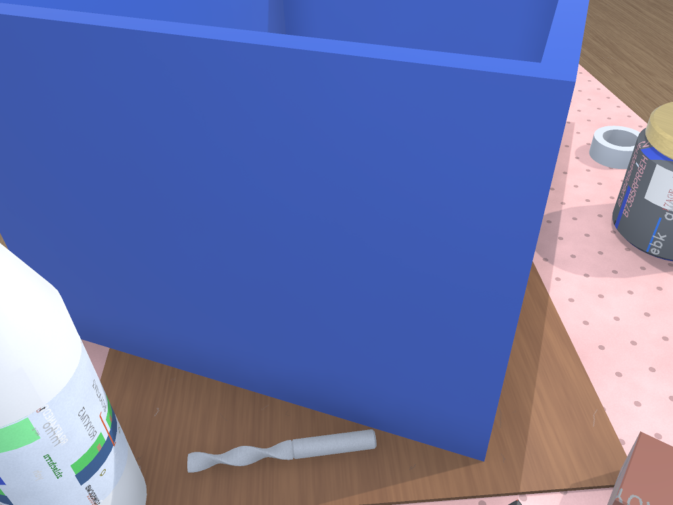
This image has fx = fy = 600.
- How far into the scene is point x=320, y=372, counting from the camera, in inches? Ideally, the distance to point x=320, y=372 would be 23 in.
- about 13 in
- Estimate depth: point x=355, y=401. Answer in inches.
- about 13 in
